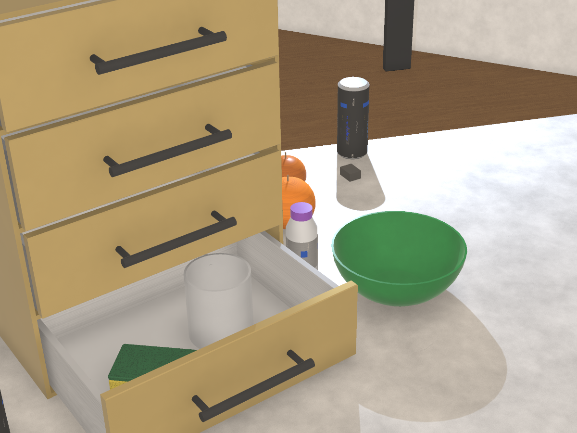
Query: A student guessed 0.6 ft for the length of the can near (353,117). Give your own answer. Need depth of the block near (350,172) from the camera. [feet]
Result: I'd estimate 5.1 ft.
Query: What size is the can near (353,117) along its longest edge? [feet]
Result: around 0.5 ft
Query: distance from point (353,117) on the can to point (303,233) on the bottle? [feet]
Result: Estimated: 1.2 ft.
